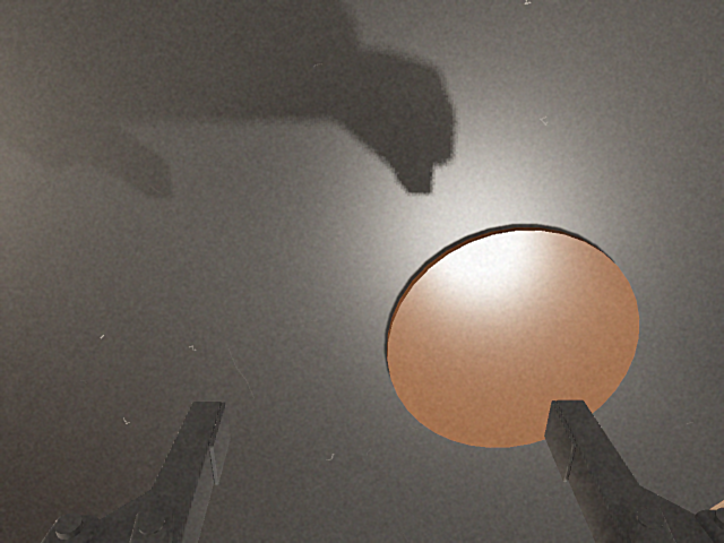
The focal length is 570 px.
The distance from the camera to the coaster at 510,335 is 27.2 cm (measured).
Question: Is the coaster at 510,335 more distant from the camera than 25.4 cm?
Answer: Yes

